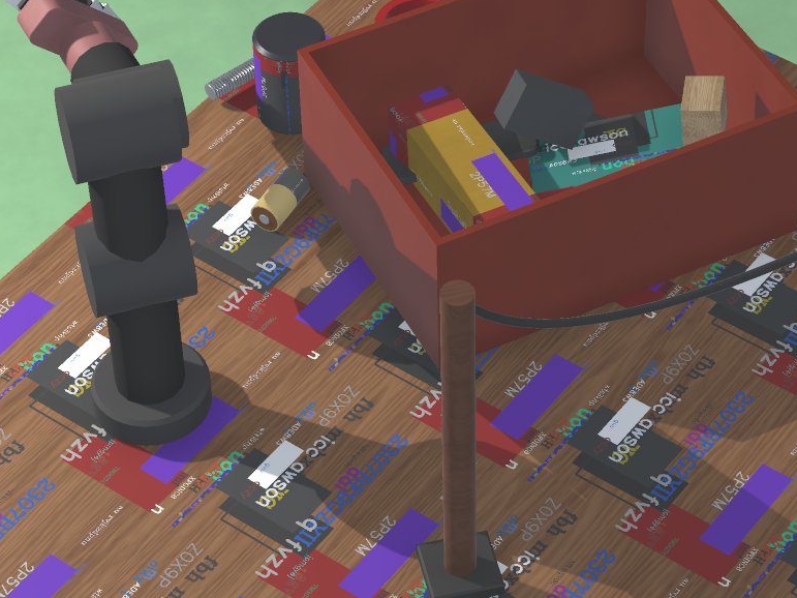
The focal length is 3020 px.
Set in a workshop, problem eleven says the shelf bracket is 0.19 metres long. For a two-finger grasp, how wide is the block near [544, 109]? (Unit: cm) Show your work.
Distance ≈ 295.0 cm
Opposite edges: (535, 138), (553, 80)
Apparent size = √((553 − 535)² + (138 − 80)²) = 61 px
Actual size = distance × apparent size ÷ focal length = 295.0 × 61 ÷ 3020 = 6.0 cm
